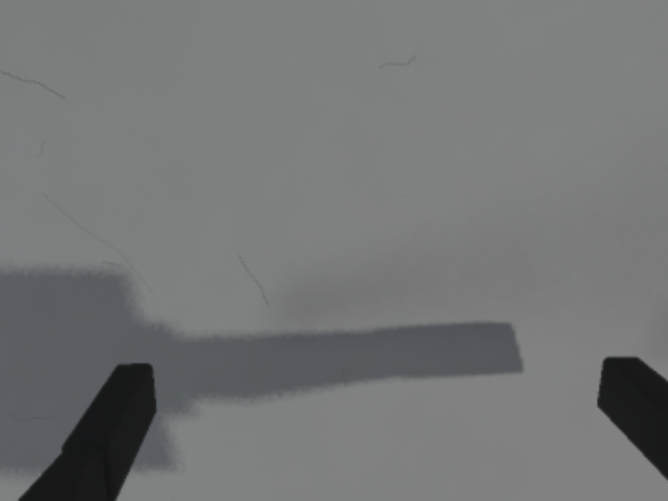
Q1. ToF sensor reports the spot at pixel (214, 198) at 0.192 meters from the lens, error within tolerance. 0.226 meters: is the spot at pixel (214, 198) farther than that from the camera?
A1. No

